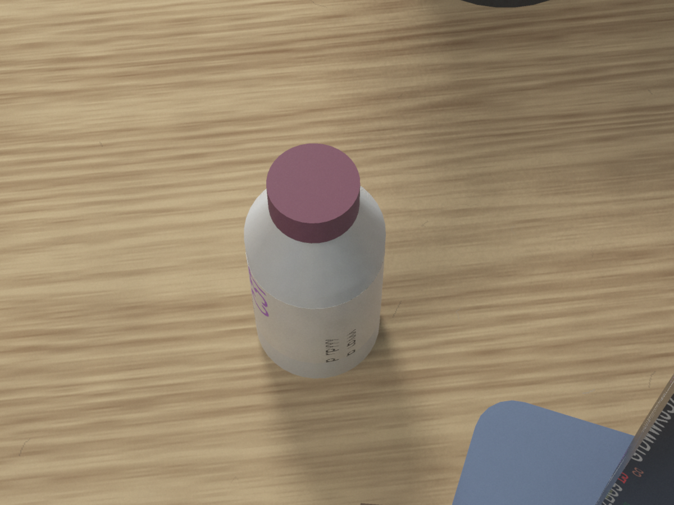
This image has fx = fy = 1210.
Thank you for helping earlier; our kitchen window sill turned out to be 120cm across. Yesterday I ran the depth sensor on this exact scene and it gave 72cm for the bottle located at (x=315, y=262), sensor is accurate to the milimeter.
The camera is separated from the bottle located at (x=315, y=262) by 72cm.
